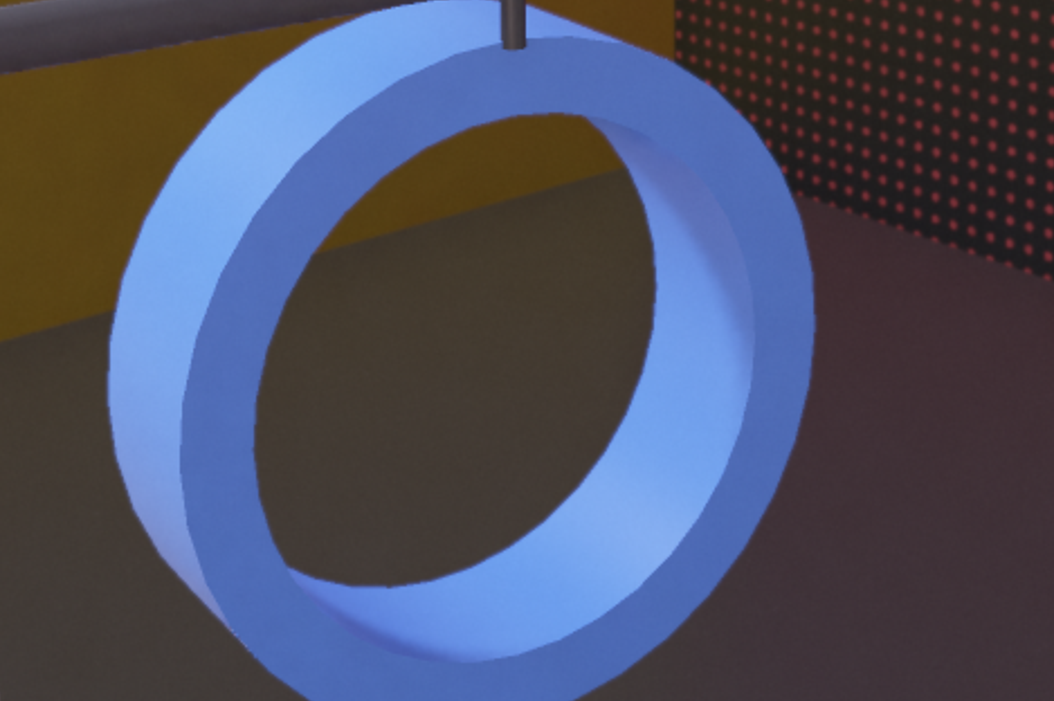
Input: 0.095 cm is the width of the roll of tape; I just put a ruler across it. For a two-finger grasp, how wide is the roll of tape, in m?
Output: That 0.095 cm doesn't fit this picture. I'd estimate 0.095 meters.
